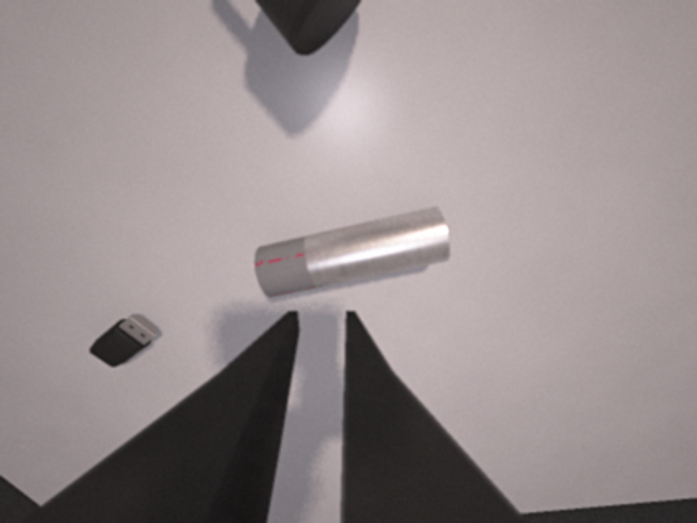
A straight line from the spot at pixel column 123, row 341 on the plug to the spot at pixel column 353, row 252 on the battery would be 0.12 metres long.
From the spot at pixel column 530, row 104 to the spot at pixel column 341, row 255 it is 0.08 metres.
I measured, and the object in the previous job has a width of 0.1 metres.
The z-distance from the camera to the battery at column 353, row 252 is 0.1 metres.
